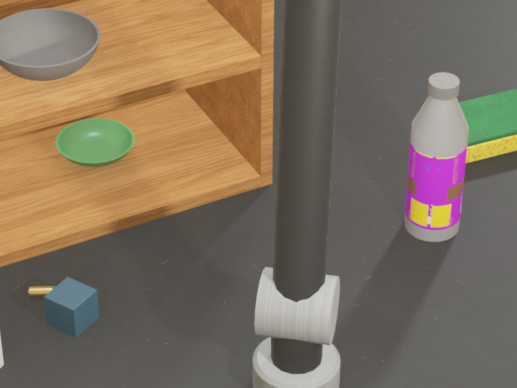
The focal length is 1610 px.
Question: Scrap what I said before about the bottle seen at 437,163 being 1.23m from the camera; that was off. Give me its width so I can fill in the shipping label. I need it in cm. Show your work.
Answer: Distance from the camera ≈ 159.5 cm
Opposite edges: (409, 154), (465, 159)
Size in the image = √((465 - 409)² + (159 - 154)²) = 56 px
Real size = distance from the camera × size in the image / focal length = 159.5 × 56 / 1610 = 5.5 cm
